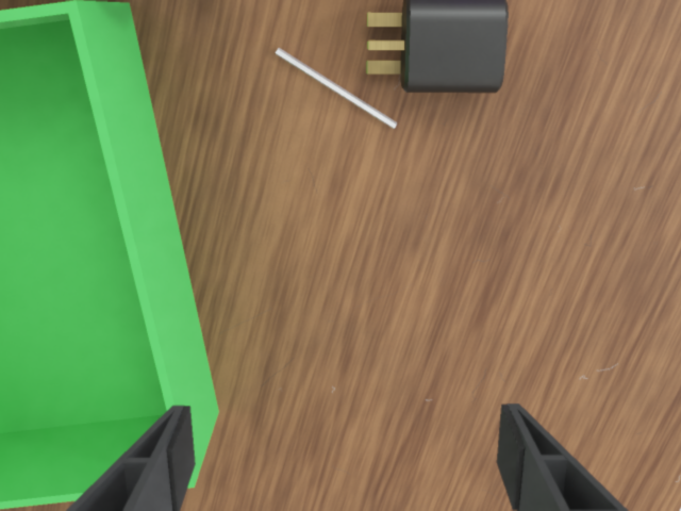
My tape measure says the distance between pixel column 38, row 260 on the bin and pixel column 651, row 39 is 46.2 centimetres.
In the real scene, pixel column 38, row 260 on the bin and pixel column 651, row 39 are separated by 46.2 centimetres, point to point.
